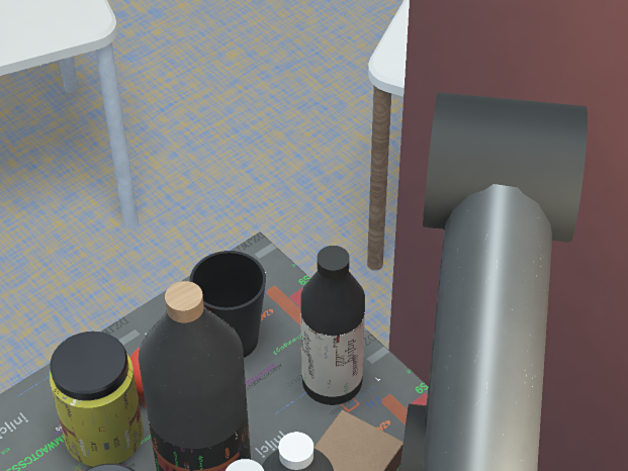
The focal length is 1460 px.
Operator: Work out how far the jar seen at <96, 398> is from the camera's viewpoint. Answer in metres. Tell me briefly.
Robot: Looks like 1.33m.
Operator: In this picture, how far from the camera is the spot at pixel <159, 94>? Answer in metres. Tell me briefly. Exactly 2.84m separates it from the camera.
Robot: Using the given value, 2.84m.
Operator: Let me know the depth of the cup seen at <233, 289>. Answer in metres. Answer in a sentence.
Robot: That's 1.5m.
